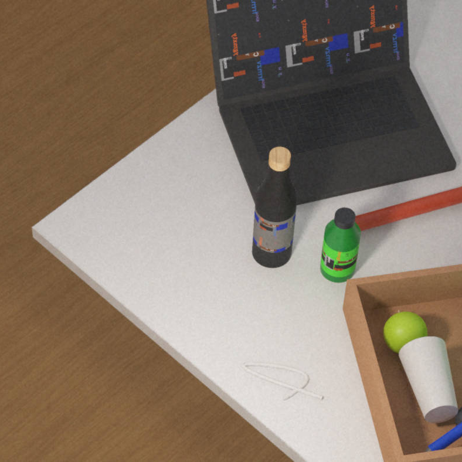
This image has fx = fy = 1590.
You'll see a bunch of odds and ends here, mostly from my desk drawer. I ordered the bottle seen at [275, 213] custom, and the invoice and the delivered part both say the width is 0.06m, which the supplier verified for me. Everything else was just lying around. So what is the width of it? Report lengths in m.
0.06

